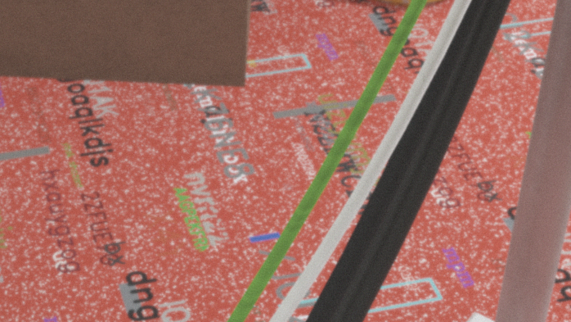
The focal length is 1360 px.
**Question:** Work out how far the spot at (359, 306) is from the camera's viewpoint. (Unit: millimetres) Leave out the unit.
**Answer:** 359

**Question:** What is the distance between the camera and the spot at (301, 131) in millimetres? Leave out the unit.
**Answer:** 712

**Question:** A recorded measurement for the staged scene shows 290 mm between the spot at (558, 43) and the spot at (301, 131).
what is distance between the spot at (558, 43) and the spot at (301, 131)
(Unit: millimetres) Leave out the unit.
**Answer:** 290

